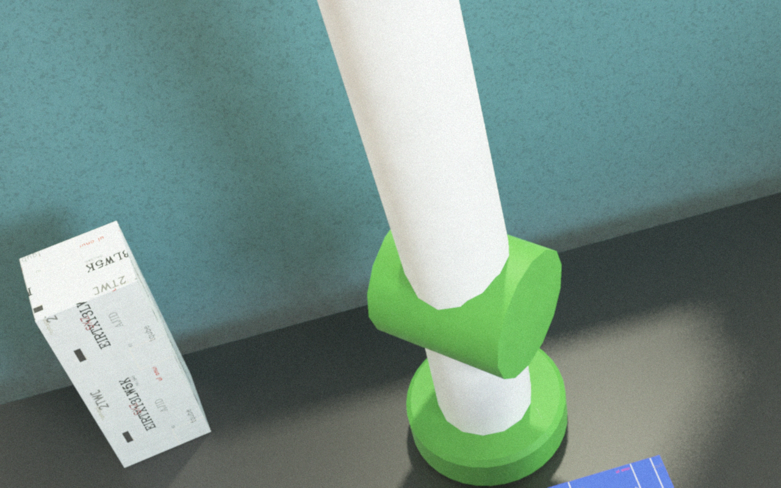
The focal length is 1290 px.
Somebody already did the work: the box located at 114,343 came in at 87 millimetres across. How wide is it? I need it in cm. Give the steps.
Physical span = 8.7 cm, as given
So the width is 8.7 cm.
